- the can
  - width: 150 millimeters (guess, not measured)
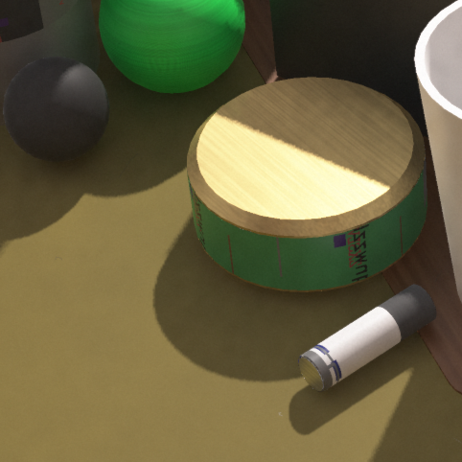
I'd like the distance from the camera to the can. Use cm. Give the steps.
Actual size ~ 8.3 cm
Opposite edges: (190, 191), (425, 178)
Apparent size = sqrt((425 - 190)**2 + (191 - 178)**2) = 235 px
Focal length ~ 2070 px
Depth = focal length * actual size / apparent size = 2070 * 8.3 / 235 = 73.1 cm
